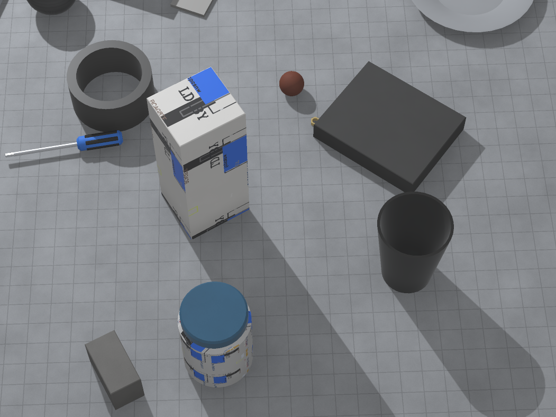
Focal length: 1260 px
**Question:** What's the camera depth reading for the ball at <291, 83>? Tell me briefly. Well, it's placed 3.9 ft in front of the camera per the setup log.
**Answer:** 3.9 ft from the camera.

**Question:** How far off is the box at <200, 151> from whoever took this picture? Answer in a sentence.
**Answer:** The depth is 3.3 ft.

